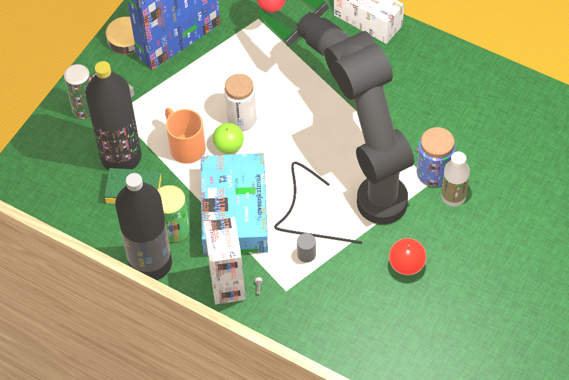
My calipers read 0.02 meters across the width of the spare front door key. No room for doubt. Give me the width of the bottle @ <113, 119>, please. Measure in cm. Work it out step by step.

Depth ≈ 301.1 cm
Opposite edges: (91, 120), (133, 111)
Apparent size = √((133 - 91)² + (120 - 111)²) = 43 px
Focal length ≈ 1490 px
Real size = depth × apparent size / focal length = 301.1 × 43 / 1490 = 8.7 cm
